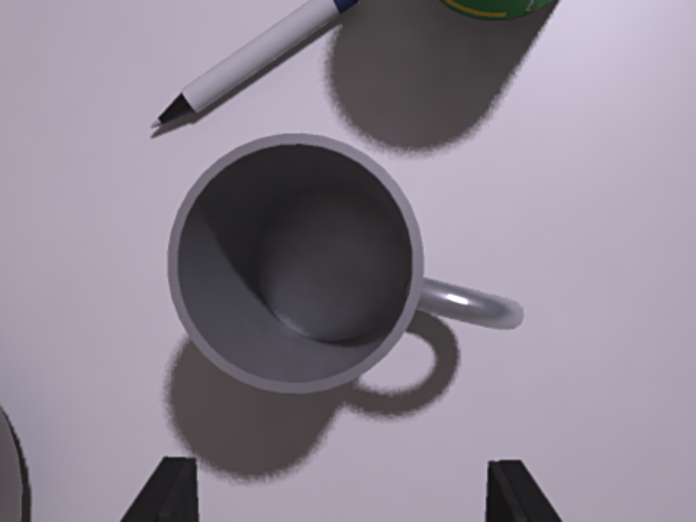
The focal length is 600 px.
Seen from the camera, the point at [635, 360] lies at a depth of 25.7 cm.
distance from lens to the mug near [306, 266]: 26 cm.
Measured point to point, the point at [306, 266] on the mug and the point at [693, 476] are 18 cm apart.
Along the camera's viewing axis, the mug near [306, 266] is 26 cm out.
